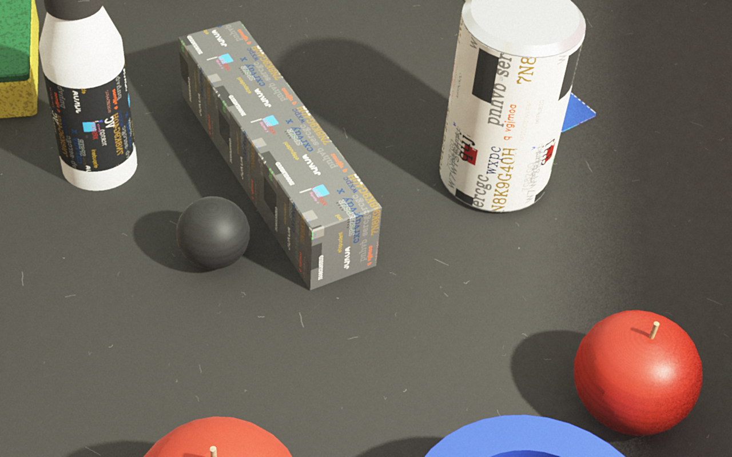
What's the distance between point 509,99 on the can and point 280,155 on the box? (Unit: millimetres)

128 millimetres or so.

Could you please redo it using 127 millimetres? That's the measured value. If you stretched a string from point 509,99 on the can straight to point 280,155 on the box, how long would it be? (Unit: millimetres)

It comes to 127 millimetres.

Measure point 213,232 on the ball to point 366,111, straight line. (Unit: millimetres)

169 millimetres

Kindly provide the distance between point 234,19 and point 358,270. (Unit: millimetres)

Straight line: 245 millimetres.

